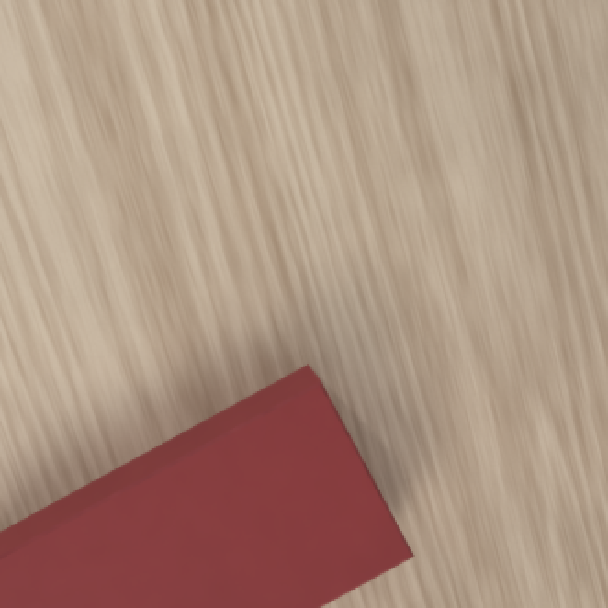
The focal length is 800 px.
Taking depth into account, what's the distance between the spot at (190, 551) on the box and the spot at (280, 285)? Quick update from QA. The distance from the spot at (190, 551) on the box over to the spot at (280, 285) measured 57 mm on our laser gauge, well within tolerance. 57 mm
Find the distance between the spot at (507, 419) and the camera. approx. 180 mm
